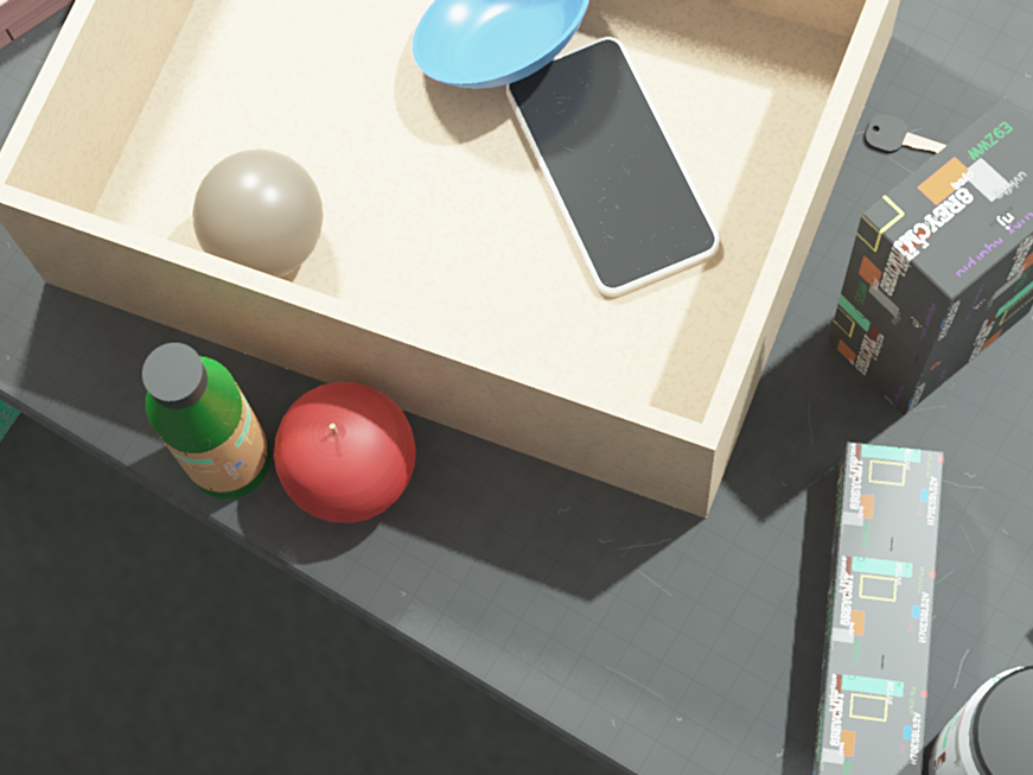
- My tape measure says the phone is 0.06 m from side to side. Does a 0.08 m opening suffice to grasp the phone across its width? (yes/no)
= Yes.
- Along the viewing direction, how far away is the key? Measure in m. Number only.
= 0.89
